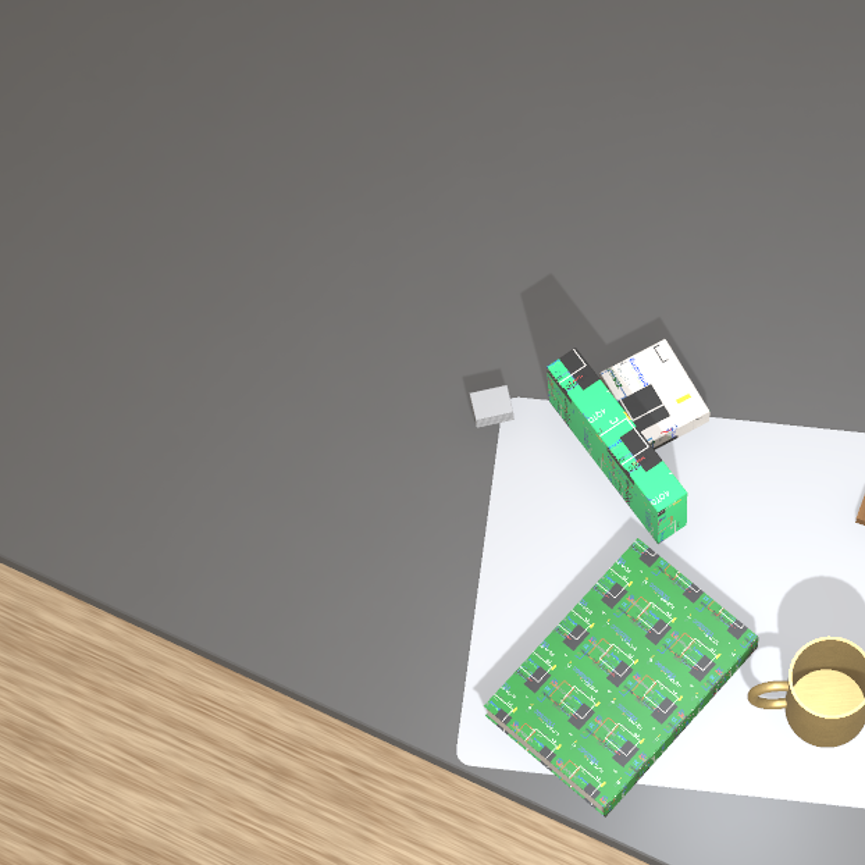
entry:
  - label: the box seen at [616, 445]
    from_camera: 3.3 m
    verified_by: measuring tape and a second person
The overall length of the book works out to 0.2 m.
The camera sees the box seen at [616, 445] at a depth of 3.3 m.
